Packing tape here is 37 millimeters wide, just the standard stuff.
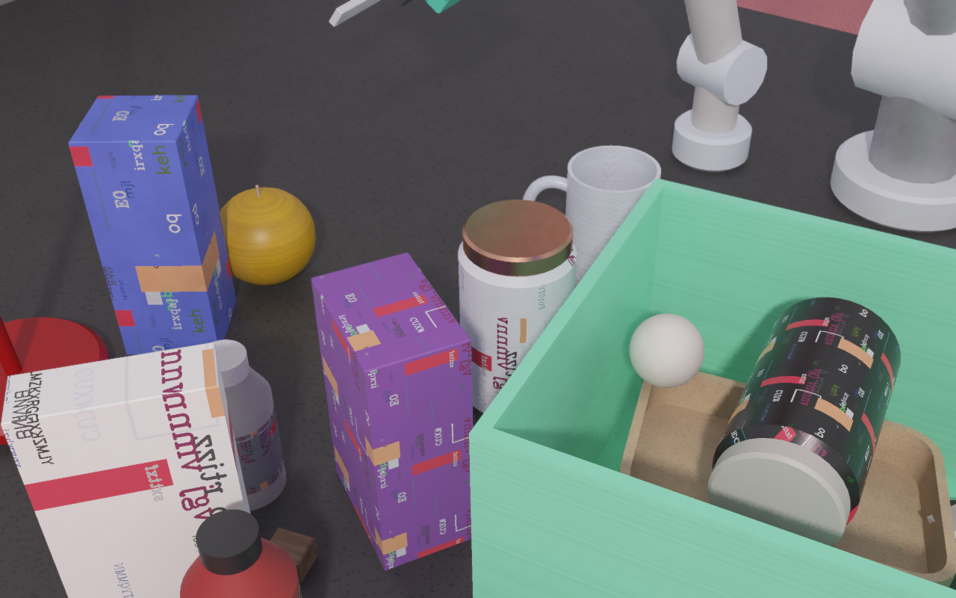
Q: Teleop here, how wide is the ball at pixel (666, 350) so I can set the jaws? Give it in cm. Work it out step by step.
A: Distance: about 60.4 cm
Endpoints: (629, 350), (703, 350)
Size in the image = 703 - 629 = 74 px
Focal length: about 1070 px
Real size = distance * size in the image / focal length = 60.4 * 74 / 1070 = 4.2 cm
